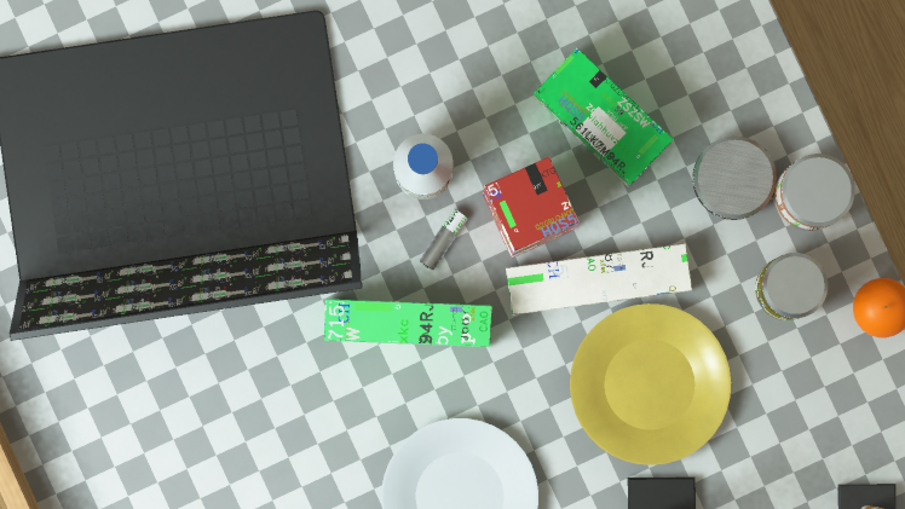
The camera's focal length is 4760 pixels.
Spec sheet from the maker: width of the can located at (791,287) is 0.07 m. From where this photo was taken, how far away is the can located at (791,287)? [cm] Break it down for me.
Physical size = 7.0 cm, as given
Edges: (759, 303), (824, 270)
Apparent size = sqrt((824 - 759)^2 + (303 - 270)^2) = 73 px
Depth = focal length * physical size / apparent size = 4760 * 7.0 / 73 = 456.4 cm
